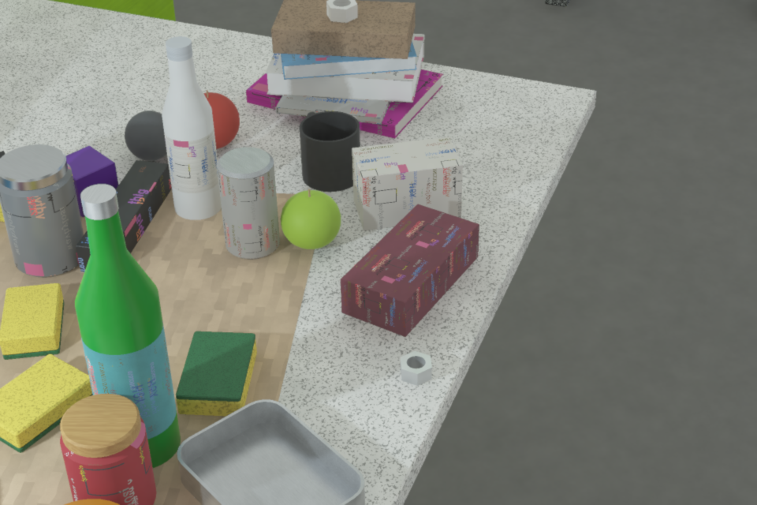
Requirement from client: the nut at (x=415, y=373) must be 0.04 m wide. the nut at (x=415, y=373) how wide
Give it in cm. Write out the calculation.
Distance from the camera ≈ 132.6 cm
Endpoints: (400, 368), (431, 368)
Size in pixels = 431 - 400 = 31 px
Focal length ≈ 1260 px
Physical size = distance from the camera · size in pixels / focal length = 132.6 · 31 / 1260 = 3.3 cm
